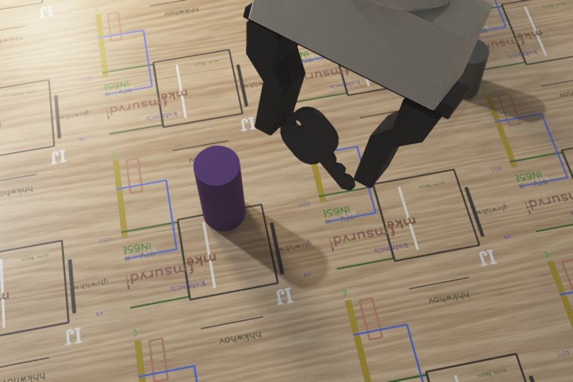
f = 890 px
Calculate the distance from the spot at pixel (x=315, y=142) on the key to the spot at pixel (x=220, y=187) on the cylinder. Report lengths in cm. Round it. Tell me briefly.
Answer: Close to 29 centimetres.
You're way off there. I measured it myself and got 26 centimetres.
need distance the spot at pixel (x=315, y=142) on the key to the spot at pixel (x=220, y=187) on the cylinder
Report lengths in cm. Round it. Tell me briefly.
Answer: Straight line: 26 centimetres.
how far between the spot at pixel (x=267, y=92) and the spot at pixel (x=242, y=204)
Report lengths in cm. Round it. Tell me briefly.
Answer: Straight line: 31 centimetres.
